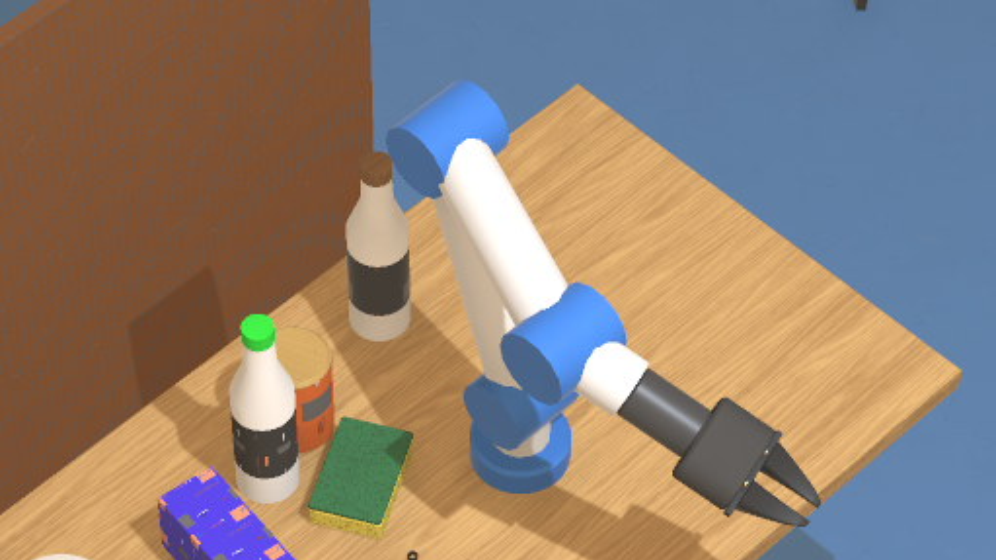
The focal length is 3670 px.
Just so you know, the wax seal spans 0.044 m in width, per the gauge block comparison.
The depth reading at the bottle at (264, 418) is 3.36 m.
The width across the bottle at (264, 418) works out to 0.06 m.
